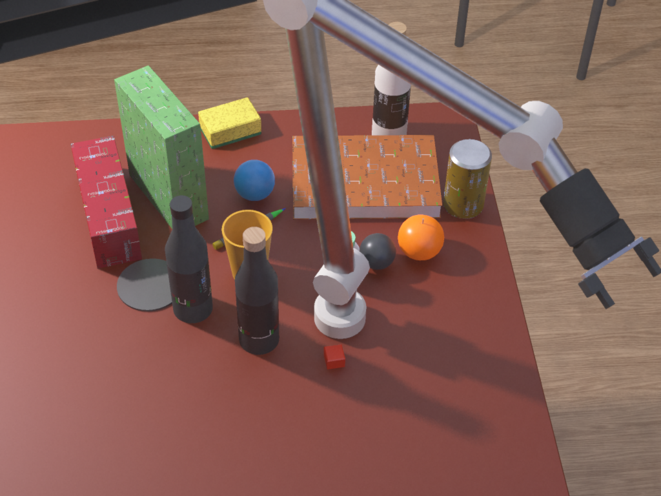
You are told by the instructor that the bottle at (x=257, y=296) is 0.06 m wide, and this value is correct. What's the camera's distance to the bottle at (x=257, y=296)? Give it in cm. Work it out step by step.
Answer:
True span ≈ 6.0 cm (your figure)
Edge pixels: (236, 291), (277, 290)
Span in pixels = √((277 − 236)² + (291 − 290)²) = 41 px
Focal length ≈ 1190 px
Depth = focal length × true span ÷ span in pixels = 1190 × 6.0 ÷ 41 = 174.1 cm
